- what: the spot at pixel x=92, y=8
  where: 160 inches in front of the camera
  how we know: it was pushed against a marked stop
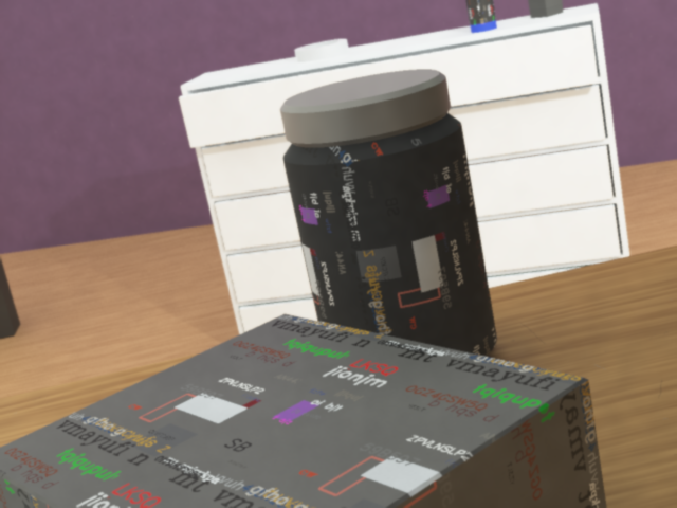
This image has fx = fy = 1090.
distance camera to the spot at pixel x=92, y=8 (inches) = 160
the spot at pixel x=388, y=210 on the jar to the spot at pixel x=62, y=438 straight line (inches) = 6.3
